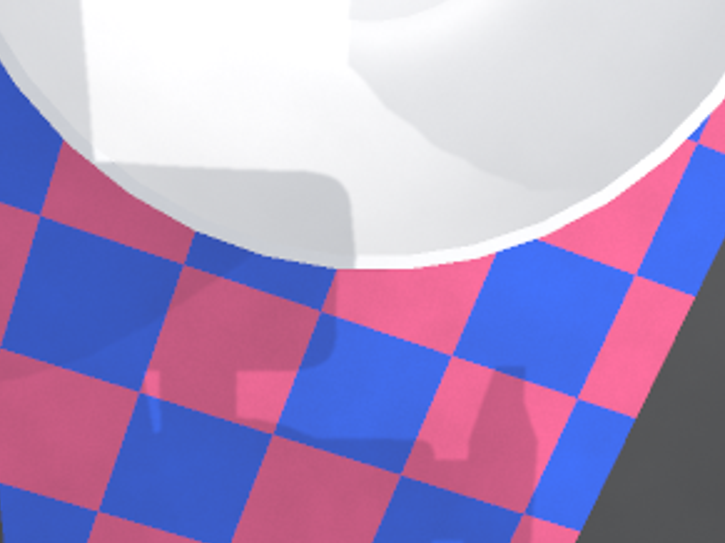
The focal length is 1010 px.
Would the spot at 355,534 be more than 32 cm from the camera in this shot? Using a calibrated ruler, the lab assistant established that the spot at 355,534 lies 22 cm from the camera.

Nope.

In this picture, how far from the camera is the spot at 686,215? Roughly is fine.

Around 20 cm.

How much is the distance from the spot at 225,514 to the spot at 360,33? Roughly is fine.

Around 10 cm.

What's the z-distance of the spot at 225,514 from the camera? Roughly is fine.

Around 22 cm.

